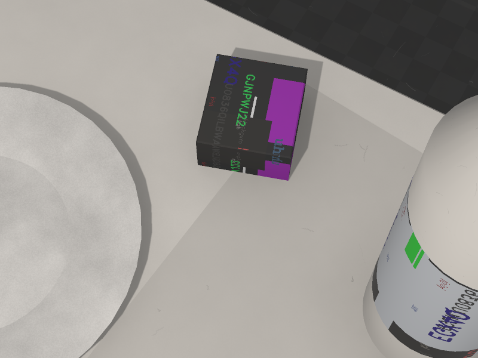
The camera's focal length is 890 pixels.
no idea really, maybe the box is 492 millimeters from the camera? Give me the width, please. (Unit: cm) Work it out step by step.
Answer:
Distance ≈ 53.5 cm
Edges: (203, 108), (298, 124)
Span in the image = √((298 − 203)² + (124 − 108)²) = 96 px
Actual span = distance × span in the image ÷ focal length = 53.5 × 96 ÷ 890 = 5.8 cm
